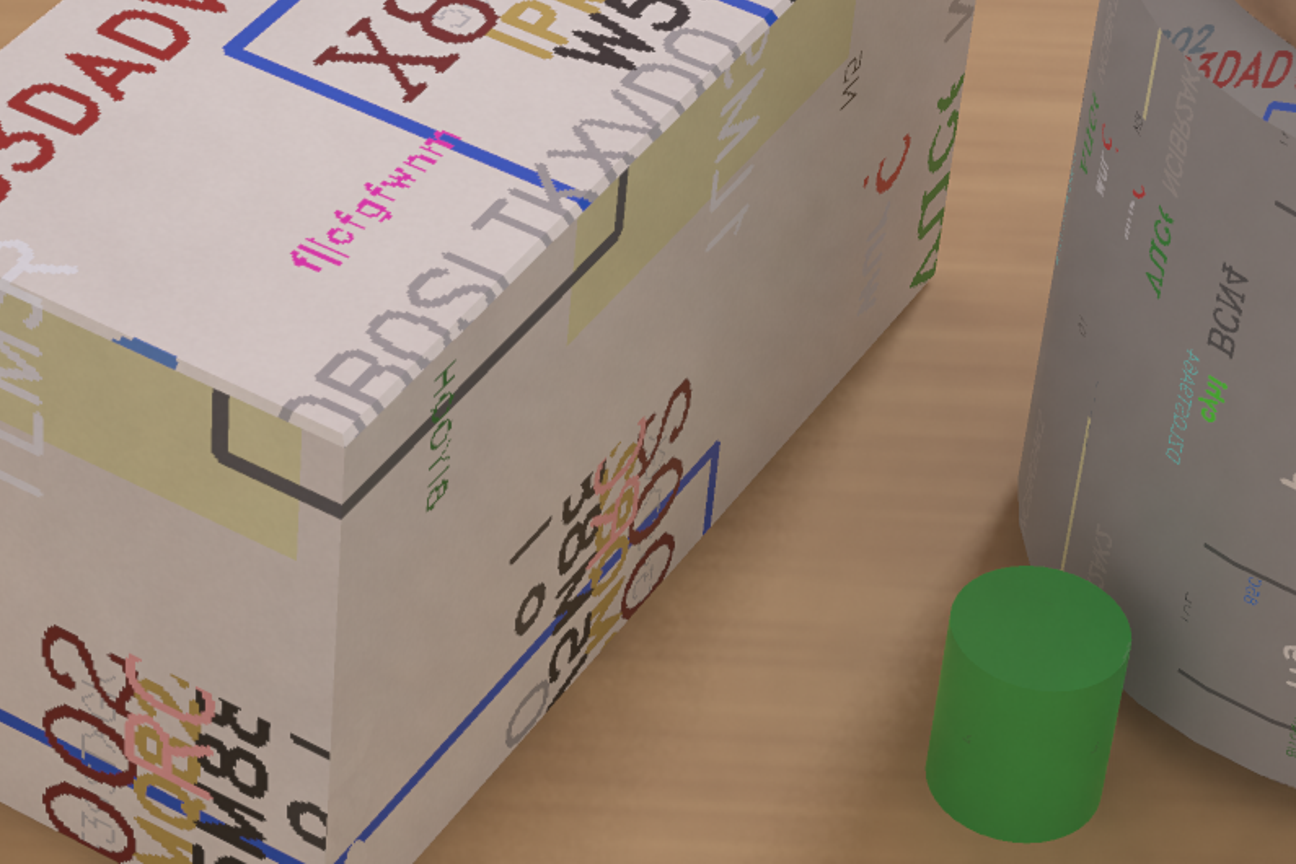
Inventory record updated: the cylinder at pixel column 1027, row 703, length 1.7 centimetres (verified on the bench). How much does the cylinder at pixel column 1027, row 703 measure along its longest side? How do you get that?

Real span ≈ 1.7 cm (your figure)
There's nothing to calculate: the length is 1.7 cm.
